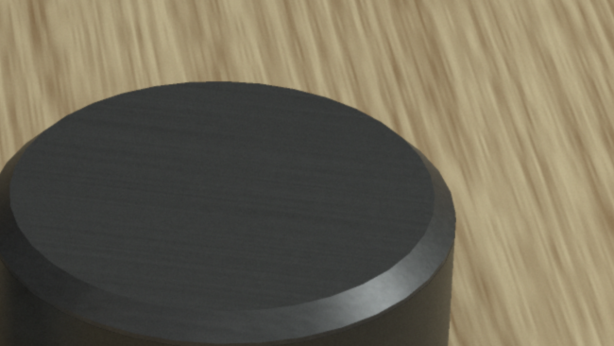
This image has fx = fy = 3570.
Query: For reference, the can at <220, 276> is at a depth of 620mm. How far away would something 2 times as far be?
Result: That would be 1240mm.
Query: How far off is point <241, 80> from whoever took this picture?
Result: Depth: 744mm.
